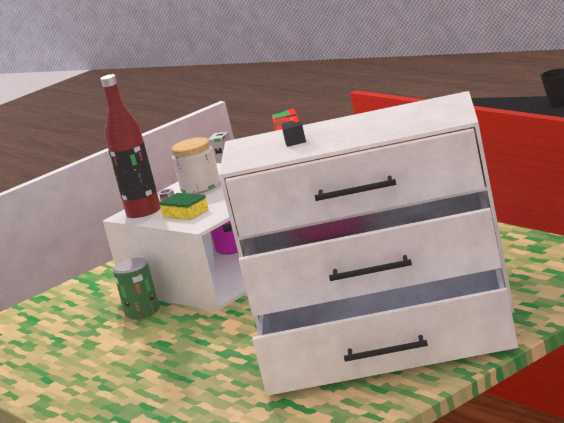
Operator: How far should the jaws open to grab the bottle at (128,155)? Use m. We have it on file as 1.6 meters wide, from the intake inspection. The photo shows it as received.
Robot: 1.6 meters can't be right. It looks like about 0.07 meters.
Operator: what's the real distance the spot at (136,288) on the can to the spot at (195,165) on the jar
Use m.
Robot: Approximately 0.31 meters
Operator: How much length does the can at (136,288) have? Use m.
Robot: Approximately 0.12 meters
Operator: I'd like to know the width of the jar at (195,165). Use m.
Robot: Approximately 0.09 meters
